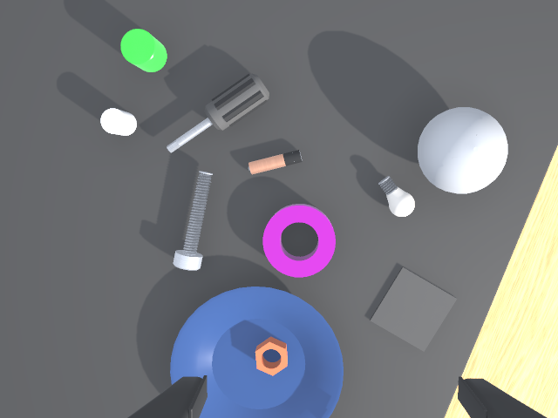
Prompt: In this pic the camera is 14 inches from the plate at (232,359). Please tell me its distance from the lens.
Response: 14 inches

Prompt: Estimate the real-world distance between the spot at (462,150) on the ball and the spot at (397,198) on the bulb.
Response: 2.3 inches

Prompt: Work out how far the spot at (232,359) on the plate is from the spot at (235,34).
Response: 9 inches

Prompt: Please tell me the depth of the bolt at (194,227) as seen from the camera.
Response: 13.3 inches

